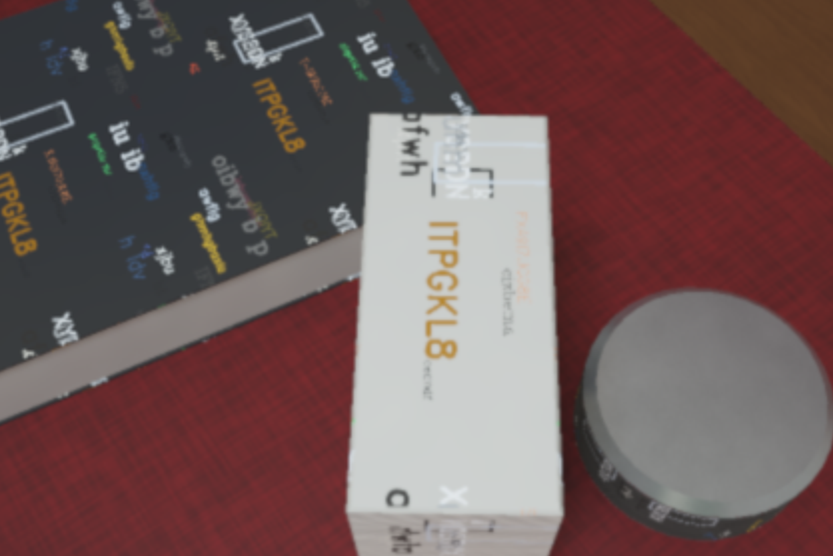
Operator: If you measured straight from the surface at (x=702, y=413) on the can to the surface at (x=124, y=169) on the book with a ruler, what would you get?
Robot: about 9 inches
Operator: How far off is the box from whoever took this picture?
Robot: about 7.6 inches
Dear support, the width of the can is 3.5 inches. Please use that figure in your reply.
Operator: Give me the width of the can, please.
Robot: 3.5 inches
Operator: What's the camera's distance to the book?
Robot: about 16 inches
